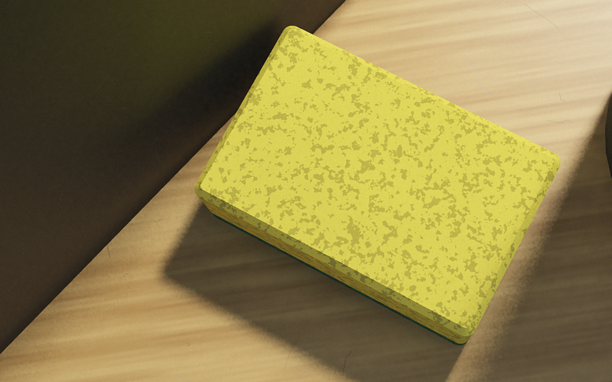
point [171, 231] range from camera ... 34.6 cm.
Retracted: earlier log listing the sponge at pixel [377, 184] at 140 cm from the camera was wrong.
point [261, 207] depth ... 31 cm.
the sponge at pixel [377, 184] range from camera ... 30.8 cm.
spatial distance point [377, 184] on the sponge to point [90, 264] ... 9.7 cm.
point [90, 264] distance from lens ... 34.5 cm.
